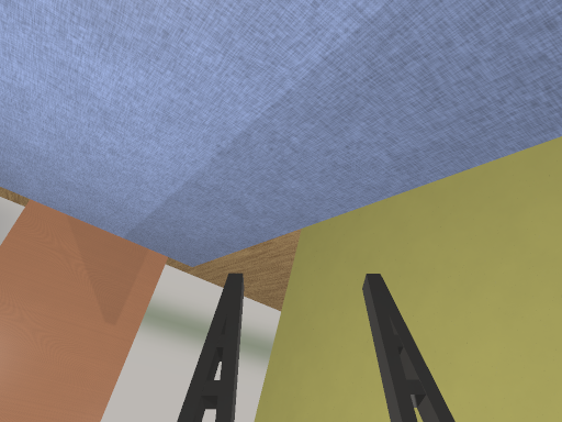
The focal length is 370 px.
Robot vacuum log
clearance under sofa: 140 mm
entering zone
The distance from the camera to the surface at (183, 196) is 582 mm.
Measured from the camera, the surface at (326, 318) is 903 mm away.
